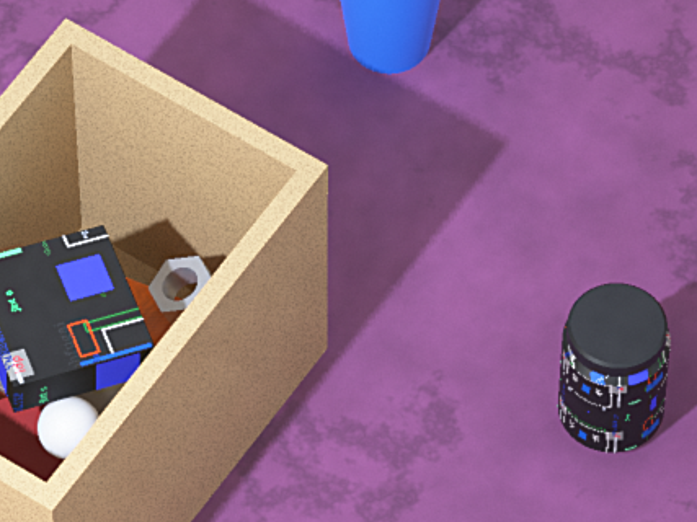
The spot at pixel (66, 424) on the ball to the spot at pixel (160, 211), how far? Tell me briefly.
It's about 0.7 ft.
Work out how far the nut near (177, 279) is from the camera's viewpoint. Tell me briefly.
Maybe 13.3 ft.
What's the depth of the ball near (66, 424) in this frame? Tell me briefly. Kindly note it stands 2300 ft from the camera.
That 2300 ft doesn't fit this picture. I'd estimate 12.9 ft.
